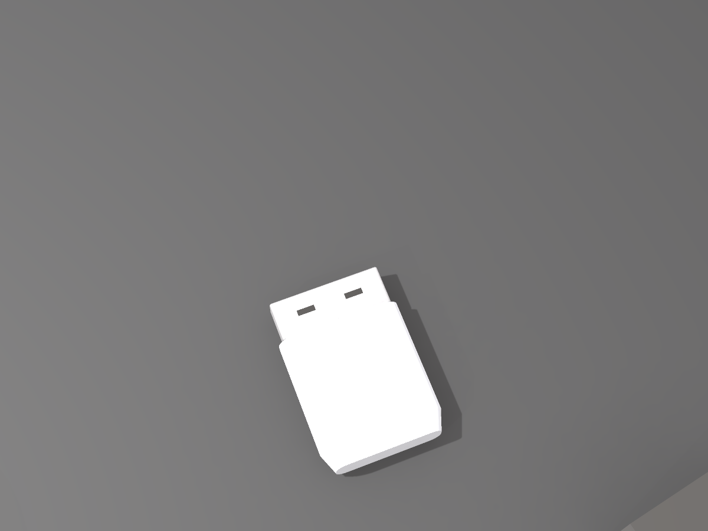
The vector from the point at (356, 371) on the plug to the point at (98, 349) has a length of 2.9 inches.
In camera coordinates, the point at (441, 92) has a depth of 14.4 inches.
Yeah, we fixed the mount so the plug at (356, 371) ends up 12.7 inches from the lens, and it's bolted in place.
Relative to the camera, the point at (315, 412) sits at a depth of 12.5 inches.
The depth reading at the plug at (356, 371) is 12.7 inches.
